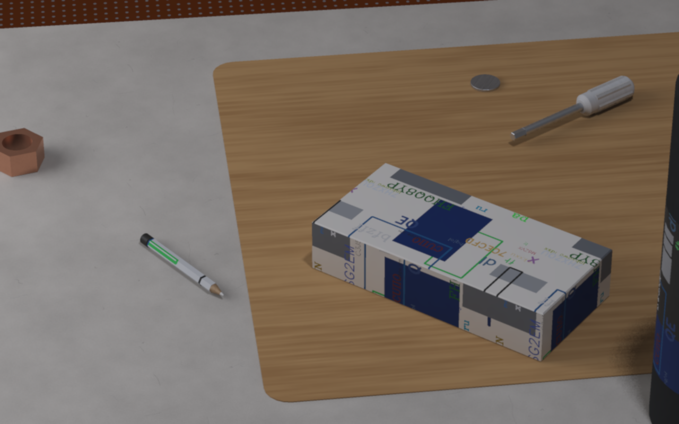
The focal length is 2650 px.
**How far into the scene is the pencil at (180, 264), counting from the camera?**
1.7 m.

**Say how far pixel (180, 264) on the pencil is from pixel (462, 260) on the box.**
0.2 m.

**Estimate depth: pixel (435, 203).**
1.7 m.

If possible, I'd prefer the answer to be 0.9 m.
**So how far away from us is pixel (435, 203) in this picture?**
1.7 m.

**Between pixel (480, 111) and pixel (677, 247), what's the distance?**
0.4 m.

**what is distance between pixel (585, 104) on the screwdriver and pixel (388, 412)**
0.4 m.

